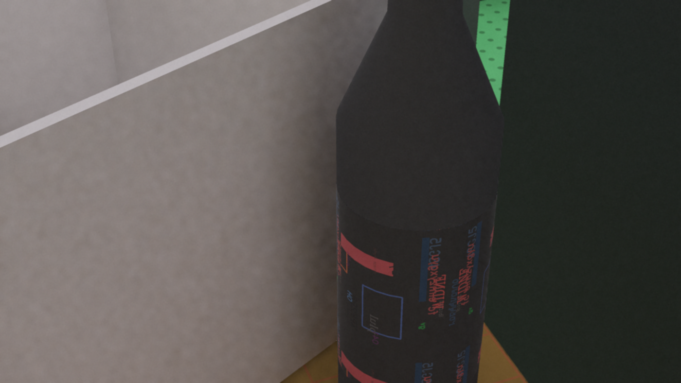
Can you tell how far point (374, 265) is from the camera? 0.46 meters
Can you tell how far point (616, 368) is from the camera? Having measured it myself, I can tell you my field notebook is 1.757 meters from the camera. 1.012 meters
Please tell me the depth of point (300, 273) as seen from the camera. 0.541 meters
